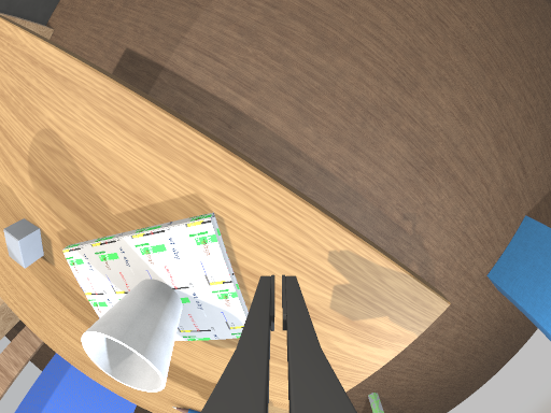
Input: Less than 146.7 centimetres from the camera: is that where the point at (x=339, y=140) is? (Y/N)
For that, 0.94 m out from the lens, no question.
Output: Y
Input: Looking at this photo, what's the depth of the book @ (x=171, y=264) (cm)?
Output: 19.6 centimetres
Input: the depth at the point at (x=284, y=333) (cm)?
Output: 23.9 centimetres
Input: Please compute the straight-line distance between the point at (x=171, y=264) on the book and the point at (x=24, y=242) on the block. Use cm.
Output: 21.1 centimetres
